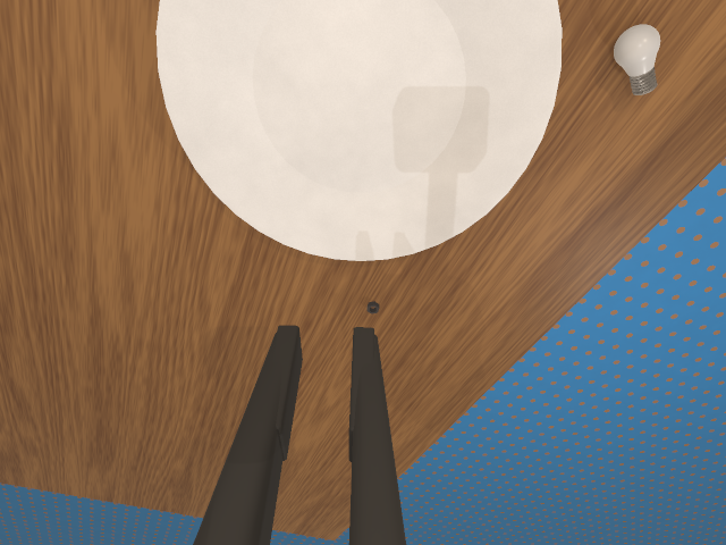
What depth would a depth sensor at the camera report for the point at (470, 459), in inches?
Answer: 67.6 inches.
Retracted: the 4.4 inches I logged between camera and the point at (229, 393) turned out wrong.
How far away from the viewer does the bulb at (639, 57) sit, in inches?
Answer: 8.4 inches.
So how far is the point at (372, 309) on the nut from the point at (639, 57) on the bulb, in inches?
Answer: 9.6 inches.
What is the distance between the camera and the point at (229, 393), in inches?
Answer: 17.3 inches.
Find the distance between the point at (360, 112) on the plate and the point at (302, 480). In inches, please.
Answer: 19.7 inches.
